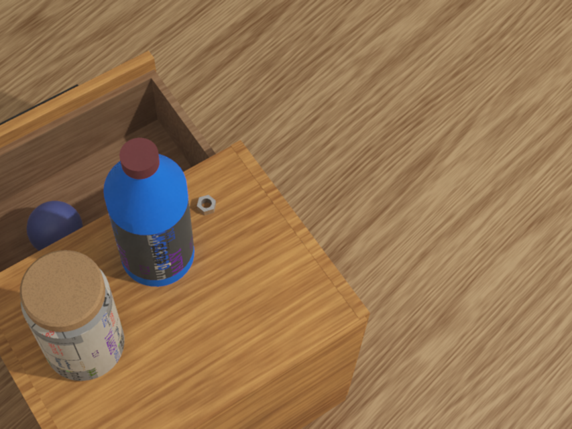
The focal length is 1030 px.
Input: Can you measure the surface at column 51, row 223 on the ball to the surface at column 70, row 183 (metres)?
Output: 0.095
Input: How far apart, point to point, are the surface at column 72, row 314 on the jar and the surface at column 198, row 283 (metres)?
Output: 0.178
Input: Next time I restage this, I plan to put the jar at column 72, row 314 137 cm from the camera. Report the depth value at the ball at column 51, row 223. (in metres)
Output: 1.032
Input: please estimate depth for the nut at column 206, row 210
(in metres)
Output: 0.969
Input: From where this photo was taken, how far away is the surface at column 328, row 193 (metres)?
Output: 1.271
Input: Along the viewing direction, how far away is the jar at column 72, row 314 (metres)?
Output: 0.787
